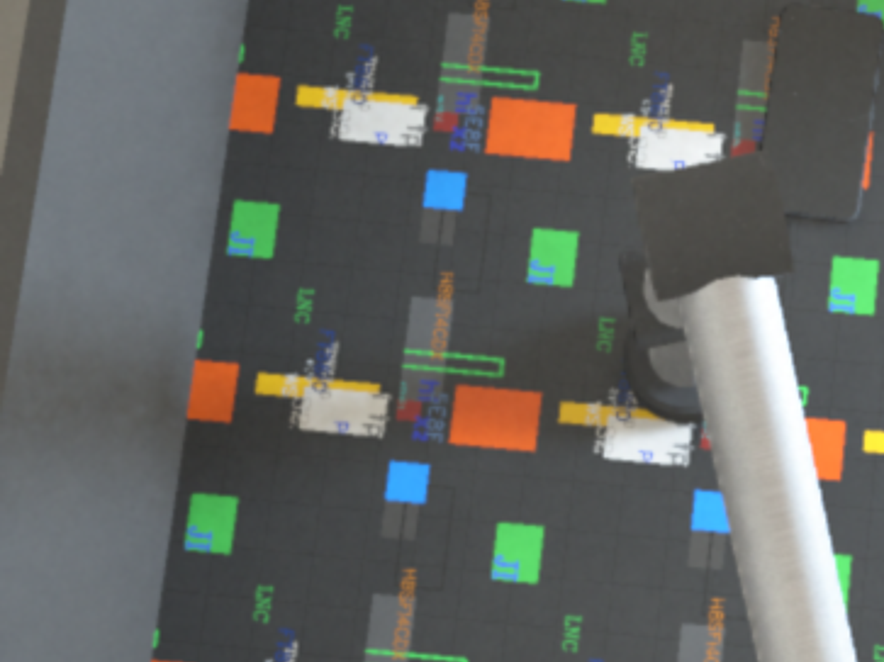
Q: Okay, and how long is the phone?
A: 15 centimetres.
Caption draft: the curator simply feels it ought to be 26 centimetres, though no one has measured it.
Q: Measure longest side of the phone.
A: 15 centimetres.
